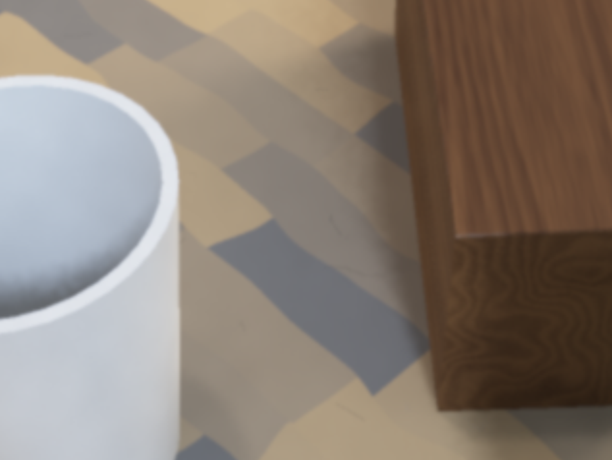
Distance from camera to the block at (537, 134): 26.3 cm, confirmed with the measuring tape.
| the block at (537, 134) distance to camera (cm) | 26.3 |
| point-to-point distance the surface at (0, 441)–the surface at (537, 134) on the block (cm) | 13.5 |
